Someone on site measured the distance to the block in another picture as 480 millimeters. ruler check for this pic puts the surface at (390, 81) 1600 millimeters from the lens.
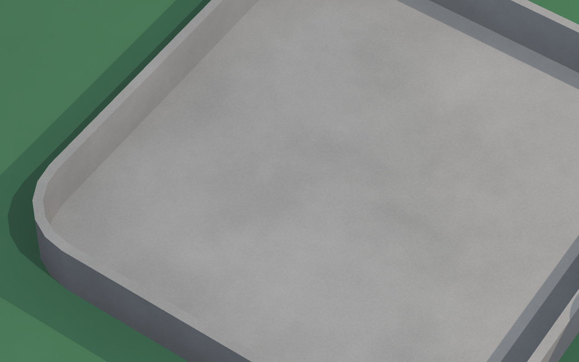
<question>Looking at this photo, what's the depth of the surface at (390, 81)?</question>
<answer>From what you told me, 1600 millimeters.</answer>
